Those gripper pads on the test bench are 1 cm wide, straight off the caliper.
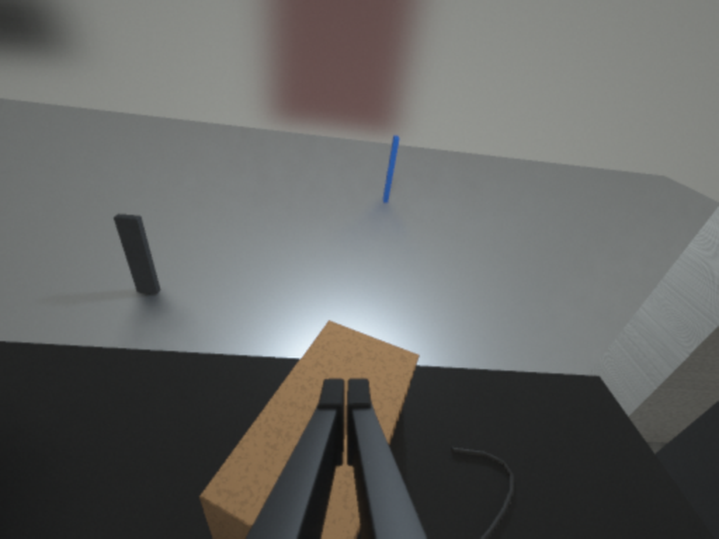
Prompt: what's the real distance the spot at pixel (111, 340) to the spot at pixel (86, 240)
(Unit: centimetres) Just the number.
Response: 90

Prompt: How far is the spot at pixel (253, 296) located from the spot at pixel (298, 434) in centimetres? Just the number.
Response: 165

